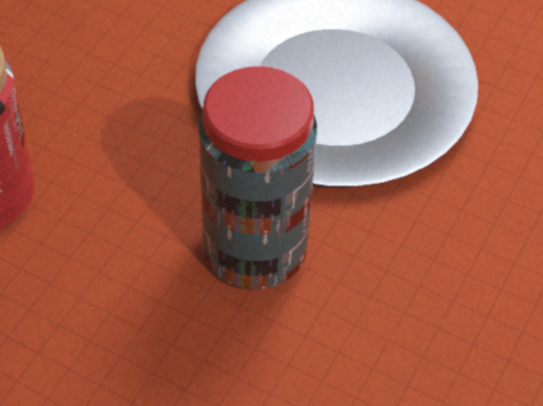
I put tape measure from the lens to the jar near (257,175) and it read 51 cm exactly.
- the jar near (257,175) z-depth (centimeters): 51
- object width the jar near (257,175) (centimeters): 5
